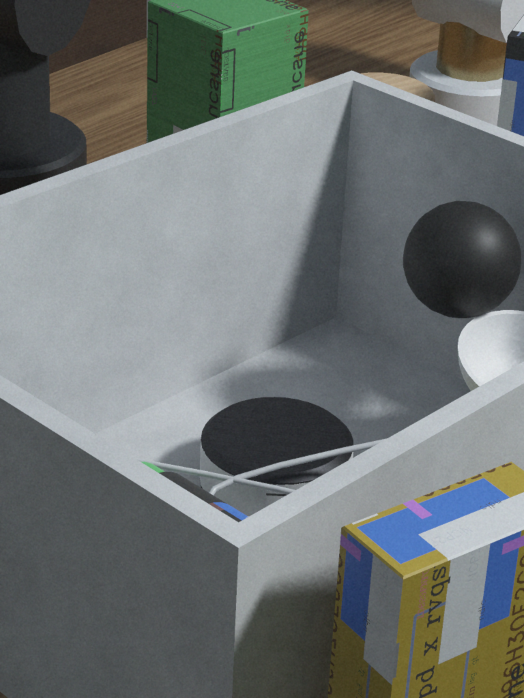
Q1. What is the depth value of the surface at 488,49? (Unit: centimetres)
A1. Its depth is about 143.6 centimeters.

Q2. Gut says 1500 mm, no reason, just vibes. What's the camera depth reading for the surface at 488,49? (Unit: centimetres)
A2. Approximately 143.6 centimeters.

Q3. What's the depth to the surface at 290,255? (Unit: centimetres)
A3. The surface at 290,255 sits about 110 centimeters away.

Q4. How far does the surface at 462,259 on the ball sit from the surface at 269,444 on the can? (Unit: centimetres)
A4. They're about 14.7 centimeters apart.

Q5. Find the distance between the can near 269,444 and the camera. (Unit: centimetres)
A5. It's about 96.4 centimeters away.

